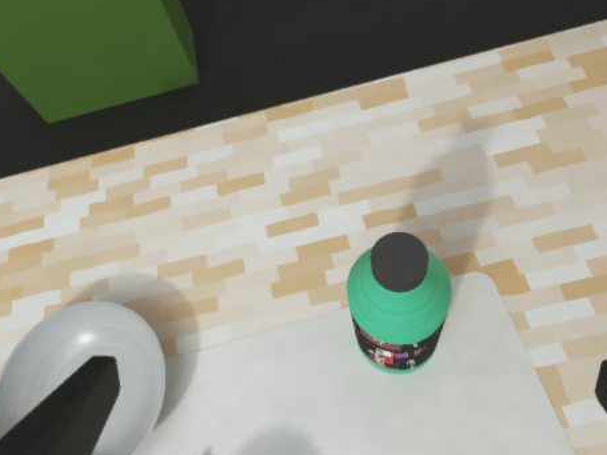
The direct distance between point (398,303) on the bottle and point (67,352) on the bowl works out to 29.8 cm.
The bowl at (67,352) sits 43.5 cm from the camera.
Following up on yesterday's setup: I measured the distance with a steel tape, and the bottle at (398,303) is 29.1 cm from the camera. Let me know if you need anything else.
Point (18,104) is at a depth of 159.8 cm.
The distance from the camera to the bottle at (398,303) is 29.1 cm.
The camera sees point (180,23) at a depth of 145.4 cm.
